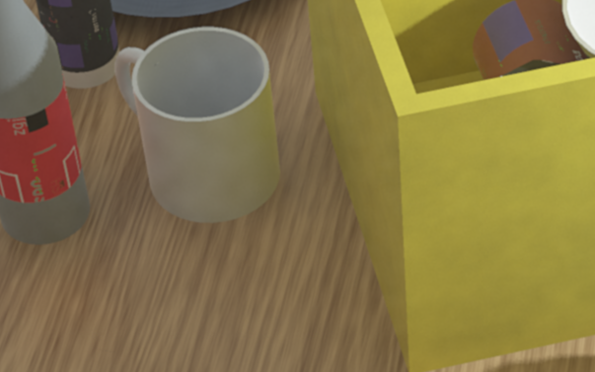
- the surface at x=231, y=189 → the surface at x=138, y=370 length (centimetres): 14
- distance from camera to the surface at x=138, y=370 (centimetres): 126
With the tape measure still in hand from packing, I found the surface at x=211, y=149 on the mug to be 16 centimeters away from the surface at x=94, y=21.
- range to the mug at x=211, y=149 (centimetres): 126
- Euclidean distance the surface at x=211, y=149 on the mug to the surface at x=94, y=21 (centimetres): 16
